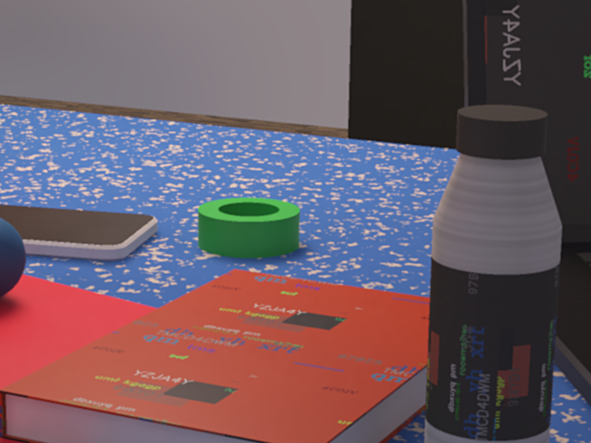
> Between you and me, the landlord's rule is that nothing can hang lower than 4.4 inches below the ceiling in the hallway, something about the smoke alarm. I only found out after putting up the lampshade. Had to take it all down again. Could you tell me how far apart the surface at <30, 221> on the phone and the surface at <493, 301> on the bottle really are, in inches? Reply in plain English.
My estimate is 15.1 inches.
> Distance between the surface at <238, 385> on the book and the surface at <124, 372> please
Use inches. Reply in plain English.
I'd say 1.7 inches.
